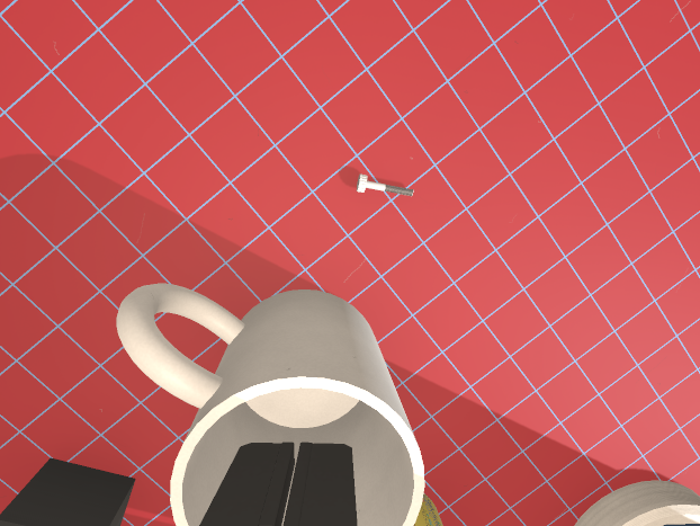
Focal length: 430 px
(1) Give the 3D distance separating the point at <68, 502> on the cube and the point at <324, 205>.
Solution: Roughly 159 millimeters
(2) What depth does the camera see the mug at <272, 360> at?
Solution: Roughly 120 millimeters
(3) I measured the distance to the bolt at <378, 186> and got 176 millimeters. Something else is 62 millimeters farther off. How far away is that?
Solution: 238 millimeters
